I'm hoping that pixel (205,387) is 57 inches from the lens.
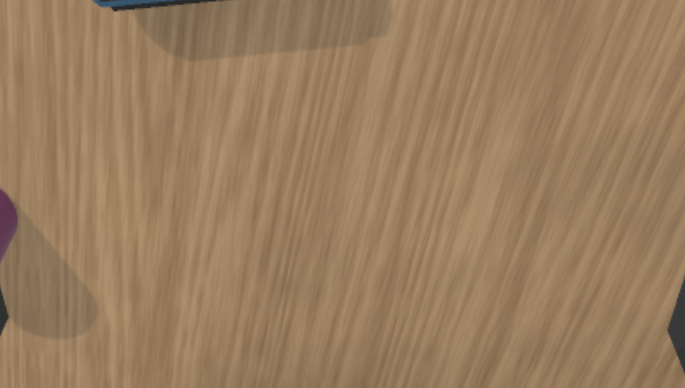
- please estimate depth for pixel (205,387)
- 13.3 inches
